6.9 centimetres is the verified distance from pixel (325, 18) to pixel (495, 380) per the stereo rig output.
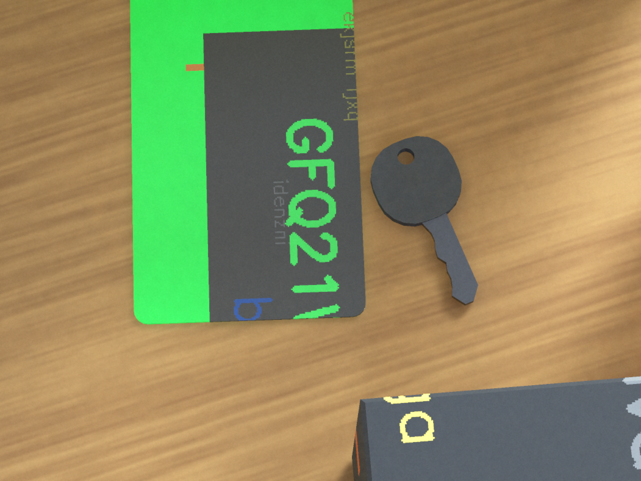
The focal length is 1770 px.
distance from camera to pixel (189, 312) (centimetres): 29.4
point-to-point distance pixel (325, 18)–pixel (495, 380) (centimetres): 6.9
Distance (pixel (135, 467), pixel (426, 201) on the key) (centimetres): 6.5
